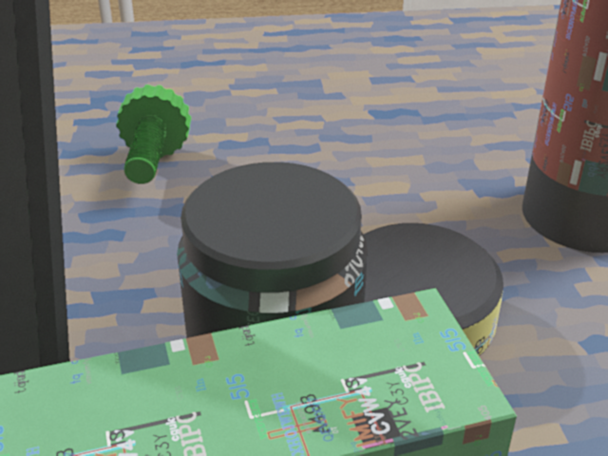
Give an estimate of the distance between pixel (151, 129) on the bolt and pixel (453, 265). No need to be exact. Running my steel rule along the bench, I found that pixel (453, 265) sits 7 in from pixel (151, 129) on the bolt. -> 7 in
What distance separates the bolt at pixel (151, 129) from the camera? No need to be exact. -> 17 in
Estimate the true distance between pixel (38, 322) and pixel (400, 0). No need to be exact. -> 81 in
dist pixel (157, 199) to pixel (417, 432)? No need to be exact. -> 10 in
